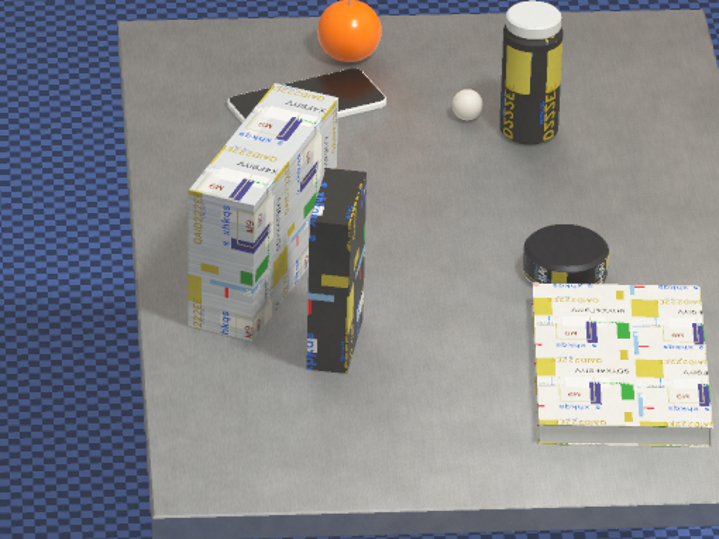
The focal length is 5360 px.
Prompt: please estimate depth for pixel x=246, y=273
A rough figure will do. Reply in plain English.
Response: I'd estimate 5.2 meters.

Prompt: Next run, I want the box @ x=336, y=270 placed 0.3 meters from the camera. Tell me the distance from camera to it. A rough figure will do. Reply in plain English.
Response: Looks like 5.1 meters.

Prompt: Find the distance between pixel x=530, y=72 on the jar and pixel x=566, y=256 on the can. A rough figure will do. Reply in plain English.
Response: Roughly 0.3 meters.

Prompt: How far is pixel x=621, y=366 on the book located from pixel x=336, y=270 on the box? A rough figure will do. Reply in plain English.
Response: I get 0.3 meters.

